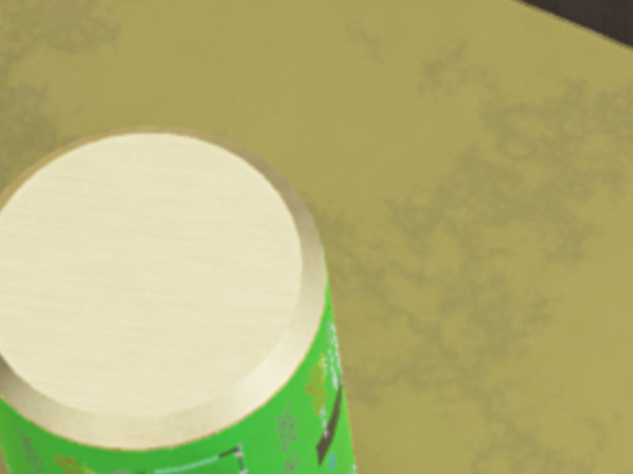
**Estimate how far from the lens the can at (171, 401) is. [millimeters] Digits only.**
729

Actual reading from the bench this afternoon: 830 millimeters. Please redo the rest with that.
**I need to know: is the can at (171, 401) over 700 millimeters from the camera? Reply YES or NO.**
YES.

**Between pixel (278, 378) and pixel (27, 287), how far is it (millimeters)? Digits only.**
55

